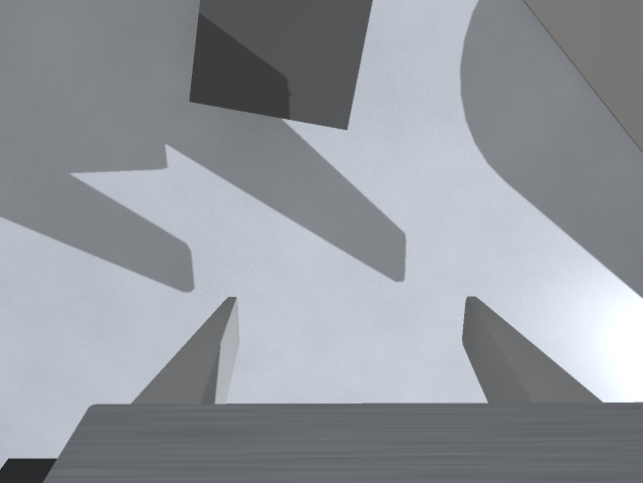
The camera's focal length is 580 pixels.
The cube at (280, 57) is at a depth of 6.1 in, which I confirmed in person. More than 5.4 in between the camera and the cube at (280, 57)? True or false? true
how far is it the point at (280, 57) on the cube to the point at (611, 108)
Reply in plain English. Straight line: 5 in.
